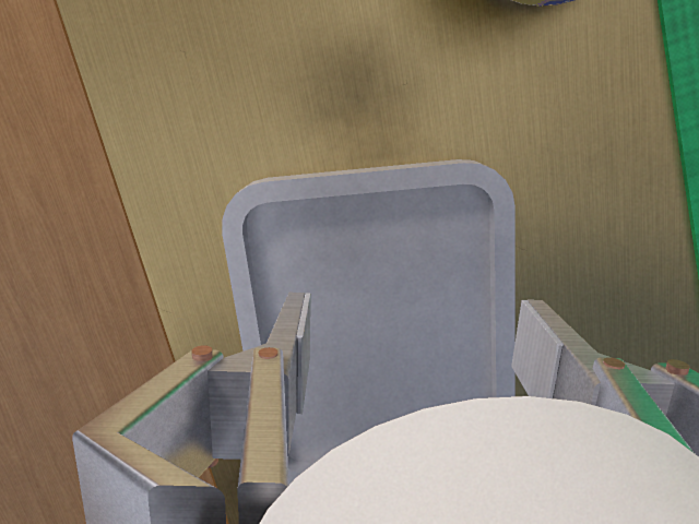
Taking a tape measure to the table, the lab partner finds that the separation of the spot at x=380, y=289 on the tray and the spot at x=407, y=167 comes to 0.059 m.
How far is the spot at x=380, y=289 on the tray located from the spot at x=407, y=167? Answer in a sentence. I get 0.059 m.
